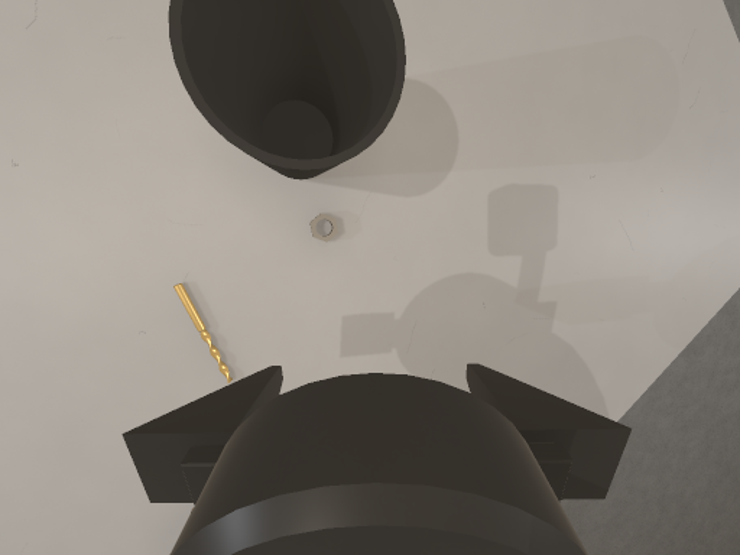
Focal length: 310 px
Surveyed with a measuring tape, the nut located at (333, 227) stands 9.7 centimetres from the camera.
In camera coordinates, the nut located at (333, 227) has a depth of 9.7 centimetres.
